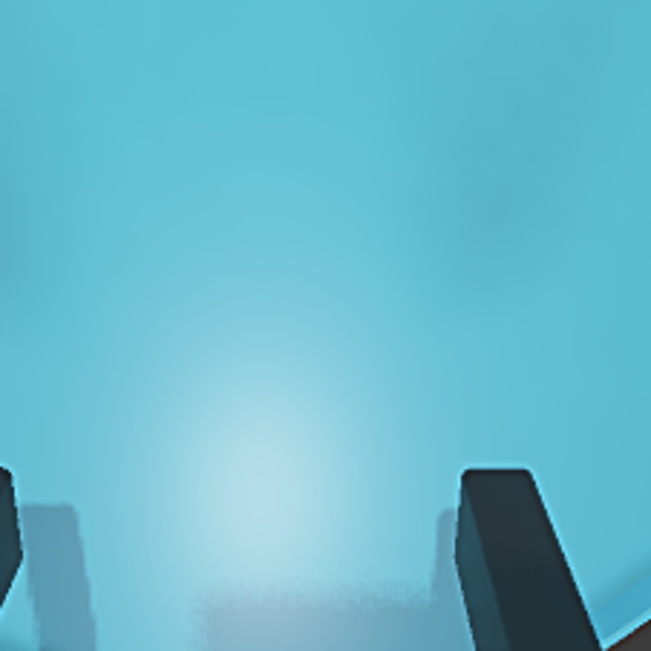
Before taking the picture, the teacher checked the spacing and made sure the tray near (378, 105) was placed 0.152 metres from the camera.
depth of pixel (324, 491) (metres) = 0.204
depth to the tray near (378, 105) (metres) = 0.152
